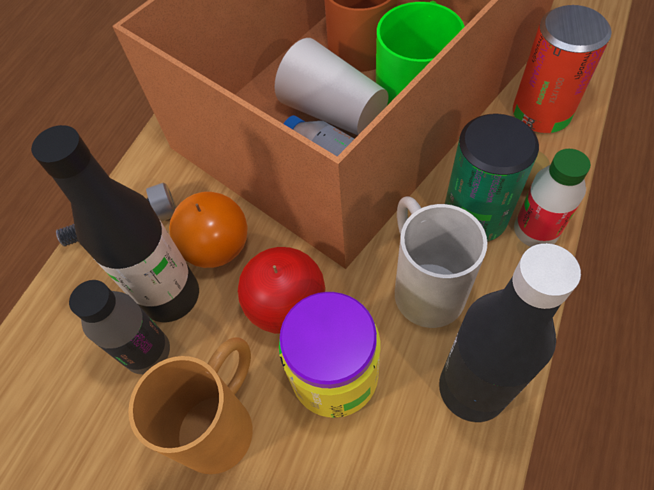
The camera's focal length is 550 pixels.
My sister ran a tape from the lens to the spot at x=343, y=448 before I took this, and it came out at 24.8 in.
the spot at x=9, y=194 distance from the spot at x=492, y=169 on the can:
85.5 in
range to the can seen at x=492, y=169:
24 in
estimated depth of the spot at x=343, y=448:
24.8 in
